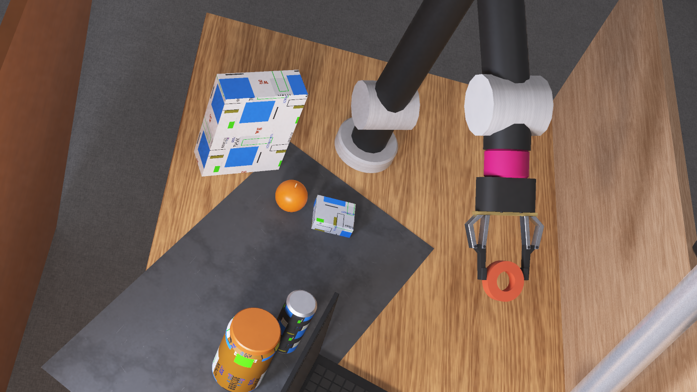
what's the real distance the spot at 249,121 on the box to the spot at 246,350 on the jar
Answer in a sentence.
The distance from the spot at 249,121 on the box to the spot at 246,350 on the jar is 1.5 ft.
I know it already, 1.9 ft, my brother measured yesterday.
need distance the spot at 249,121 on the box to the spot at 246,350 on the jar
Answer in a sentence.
The direct distance between the spot at 249,121 on the box and the spot at 246,350 on the jar works out to 1.9 ft.
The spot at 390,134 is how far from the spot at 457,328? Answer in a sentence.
Taking depth into account, the spot at 457,328 and the spot at 390,134 are 1.7 ft apart.
